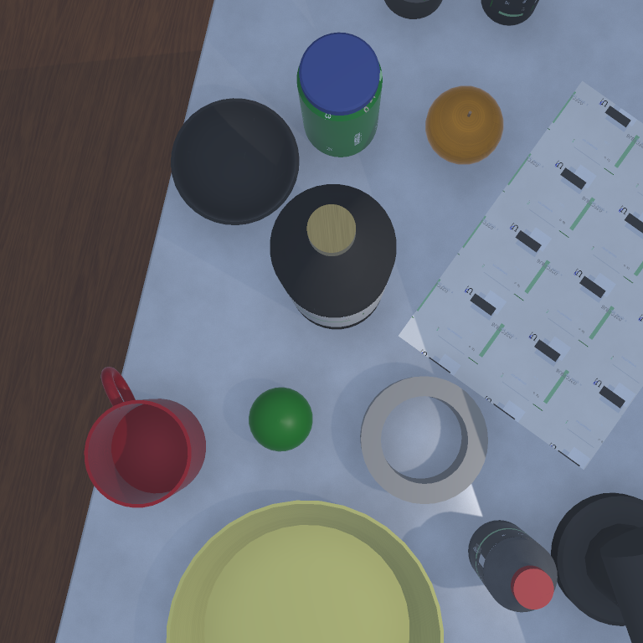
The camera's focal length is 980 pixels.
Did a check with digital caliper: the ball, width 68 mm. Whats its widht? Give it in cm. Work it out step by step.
True span = 6.8 cm (your figure)
There's nothing to calculate: the width is 6.8 cm.
